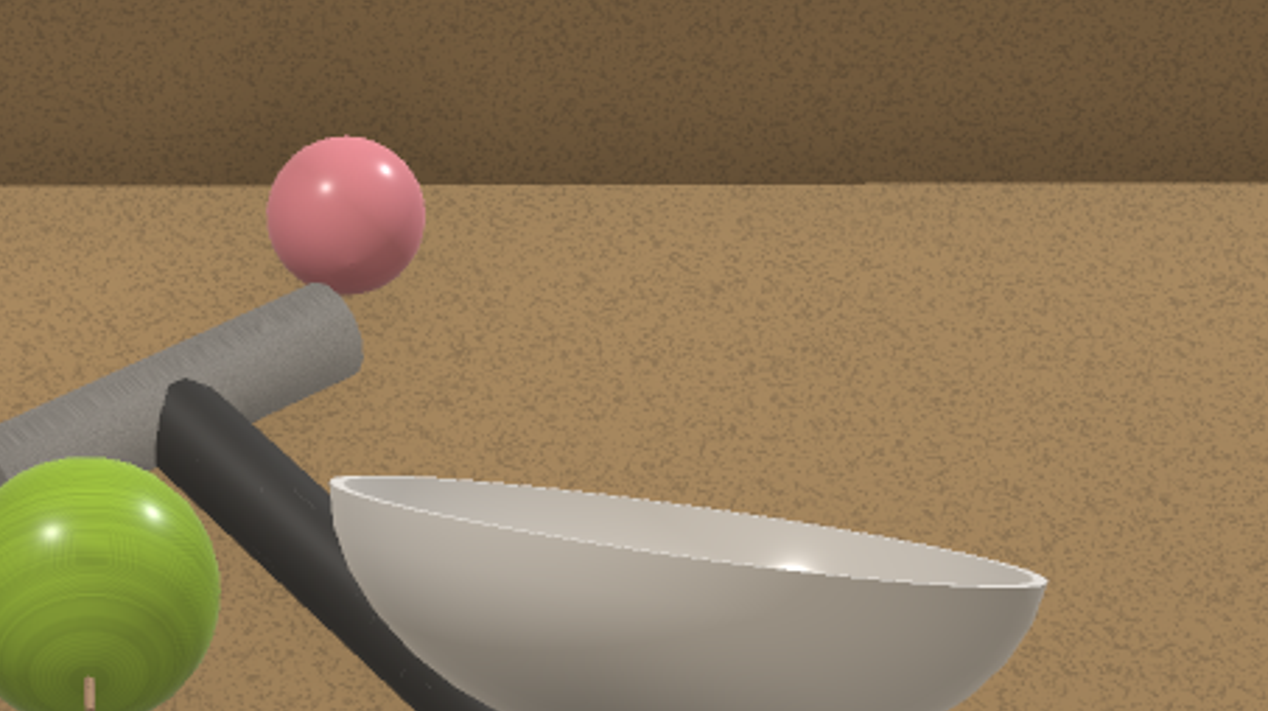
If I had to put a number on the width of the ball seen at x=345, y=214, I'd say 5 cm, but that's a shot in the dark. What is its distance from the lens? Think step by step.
Actual size ≈ 4.1 cm
Endpoints: (273, 193), (421, 235)
Size in the image = sqrt((421 - 273)^2 + (235 - 193)^2) = 154 px
Focal length ≈ 4240 px
Distance from the camera = focal length * actual size / size in the image = 4240 * 4.1 / 154 = 112.9 cm
